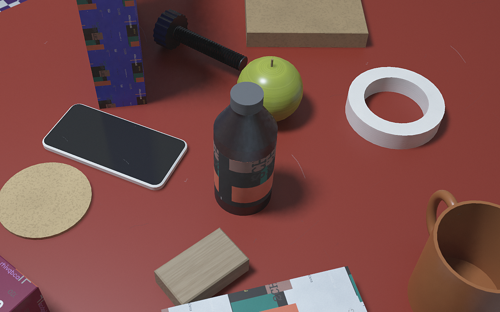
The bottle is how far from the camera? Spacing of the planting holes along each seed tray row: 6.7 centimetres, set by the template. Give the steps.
Real size ~ 5.9 cm
Opposite edges: (213, 148), (275, 148)
Apparent size = 275 - 213 = 62 px
Focal length ~ 630 px
Depth = focal length * real size / apparent size = 630 * 5.9 / 62 = 60.0 cm
